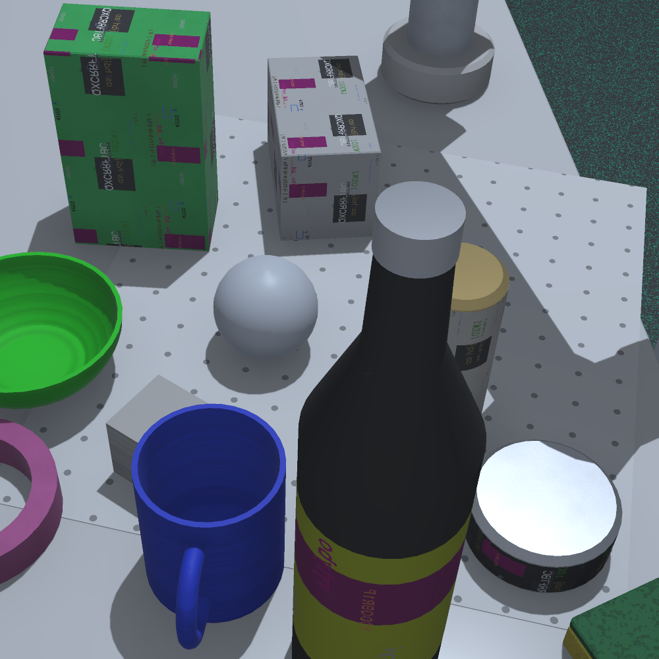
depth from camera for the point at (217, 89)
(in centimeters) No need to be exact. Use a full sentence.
The camera sees the point at (217, 89) at a depth of 93 cm.
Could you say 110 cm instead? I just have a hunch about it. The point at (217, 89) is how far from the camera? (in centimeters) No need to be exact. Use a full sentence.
The range from the camera to the point at (217, 89) is 93 cm.
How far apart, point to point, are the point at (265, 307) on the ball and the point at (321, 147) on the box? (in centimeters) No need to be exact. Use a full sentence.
The point at (265, 307) on the ball and the point at (321, 147) on the box are 14 cm apart.
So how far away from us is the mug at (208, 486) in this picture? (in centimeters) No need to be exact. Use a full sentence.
Relative to the camera, the mug at (208, 486) sits at a depth of 63 cm.
